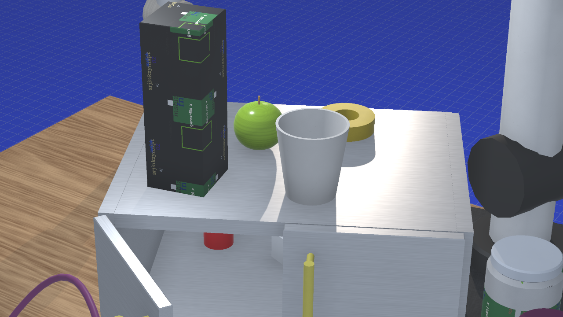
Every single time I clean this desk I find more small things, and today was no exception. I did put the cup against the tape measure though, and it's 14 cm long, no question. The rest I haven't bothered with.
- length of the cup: 14 cm.
